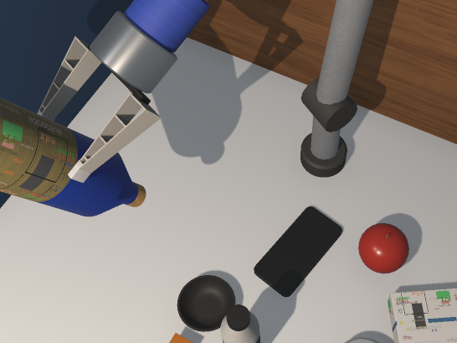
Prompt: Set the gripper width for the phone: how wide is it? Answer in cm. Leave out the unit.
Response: 7

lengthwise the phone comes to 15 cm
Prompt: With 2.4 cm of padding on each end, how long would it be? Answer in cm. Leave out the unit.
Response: 19.8

